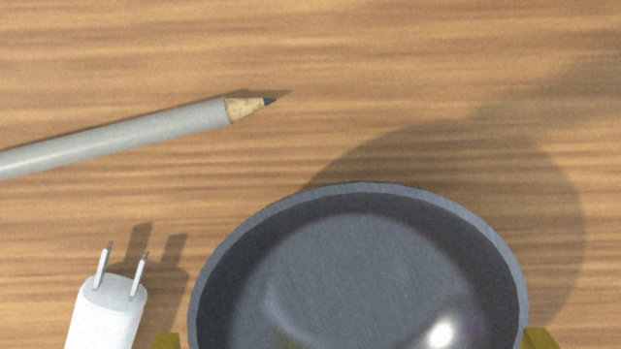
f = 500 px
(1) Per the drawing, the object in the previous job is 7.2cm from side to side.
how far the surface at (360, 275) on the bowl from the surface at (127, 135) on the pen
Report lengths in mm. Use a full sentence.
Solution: The straight-line distance between the surface at (360, 275) on the bowl and the surface at (127, 135) on the pen is 96 millimeters.
